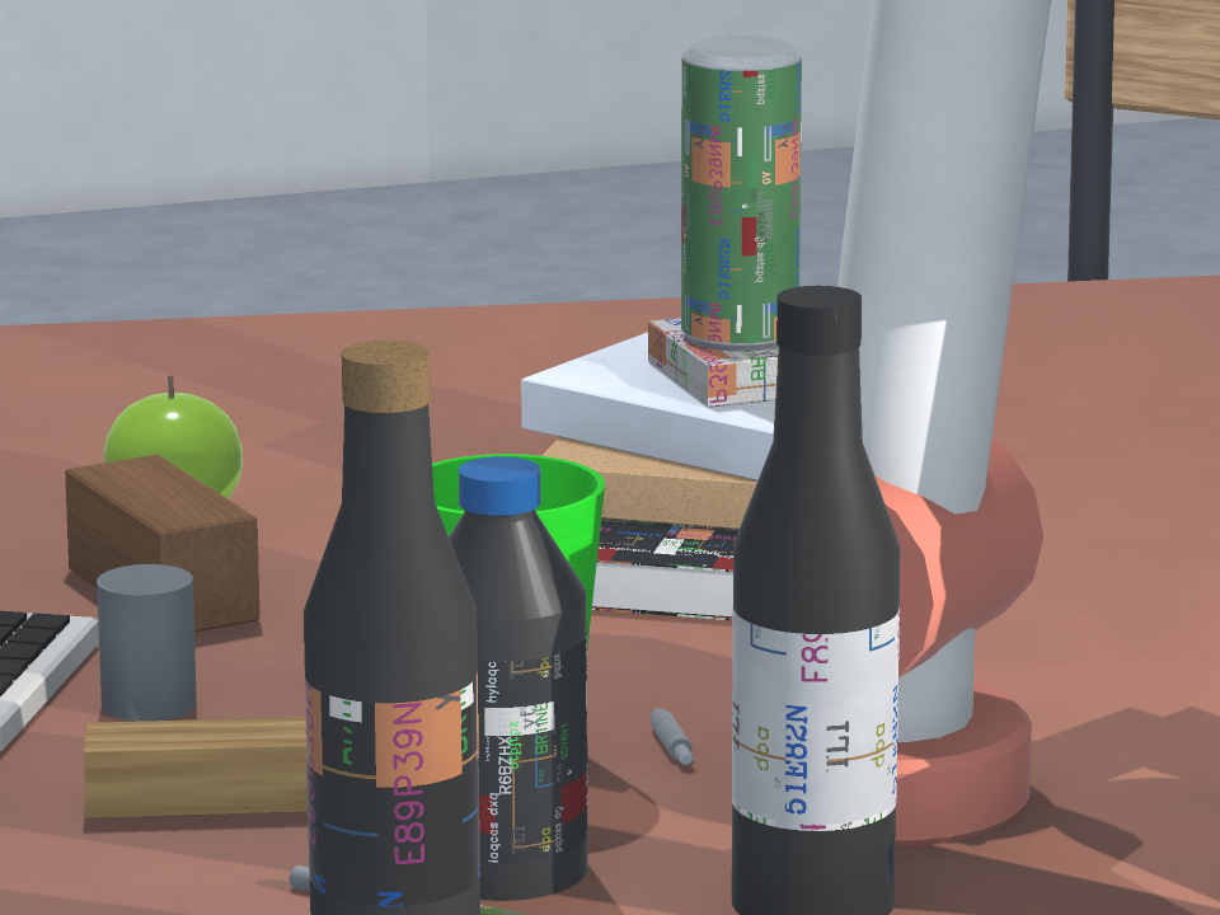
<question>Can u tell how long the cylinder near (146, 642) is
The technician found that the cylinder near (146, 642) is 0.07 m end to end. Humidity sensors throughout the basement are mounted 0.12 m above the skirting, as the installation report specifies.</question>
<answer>0.07 m.</answer>
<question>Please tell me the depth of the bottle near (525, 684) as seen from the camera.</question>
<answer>1.91 m.</answer>
